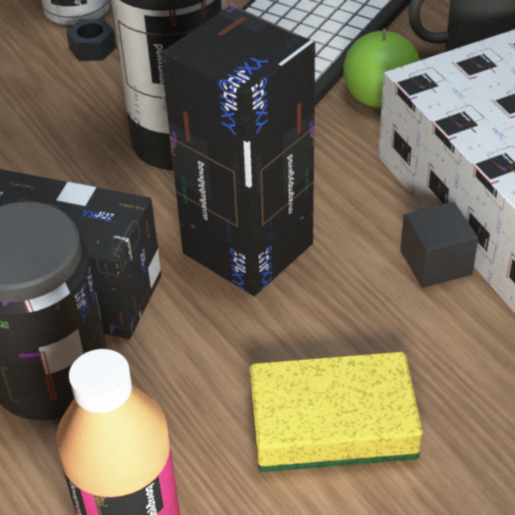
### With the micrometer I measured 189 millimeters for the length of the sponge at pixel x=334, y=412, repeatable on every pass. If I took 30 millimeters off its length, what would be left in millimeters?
159 millimeters

